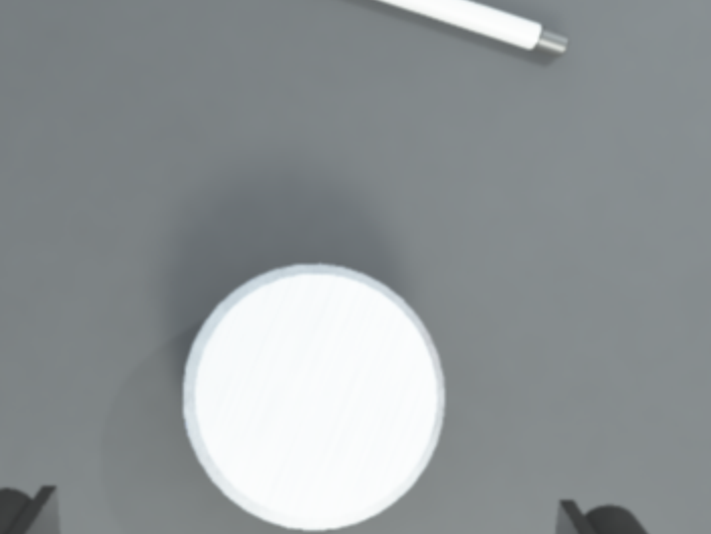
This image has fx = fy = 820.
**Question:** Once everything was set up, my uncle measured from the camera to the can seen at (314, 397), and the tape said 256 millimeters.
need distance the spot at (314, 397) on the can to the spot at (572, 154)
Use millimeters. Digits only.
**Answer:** 144

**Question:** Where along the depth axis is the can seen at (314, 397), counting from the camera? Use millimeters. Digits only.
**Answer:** 256

